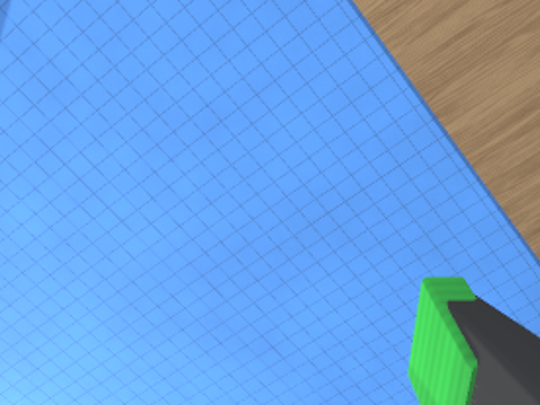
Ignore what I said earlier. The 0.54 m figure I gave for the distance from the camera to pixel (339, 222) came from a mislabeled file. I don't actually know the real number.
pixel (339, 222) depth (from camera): 0.4 m
